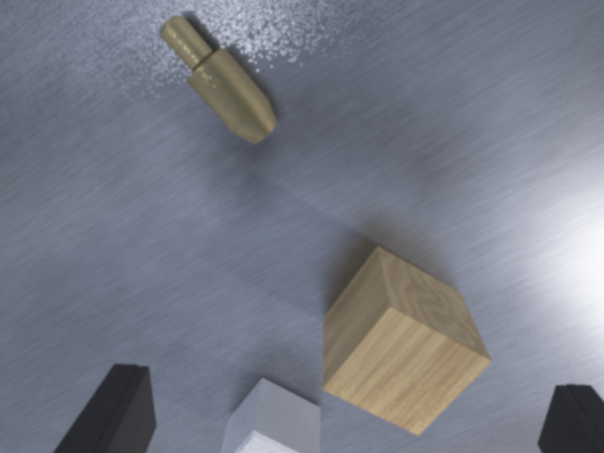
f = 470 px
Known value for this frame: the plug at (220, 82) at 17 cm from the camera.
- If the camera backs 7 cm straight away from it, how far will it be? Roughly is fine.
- 24 cm
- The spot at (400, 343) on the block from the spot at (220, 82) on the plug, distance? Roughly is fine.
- About 12 cm
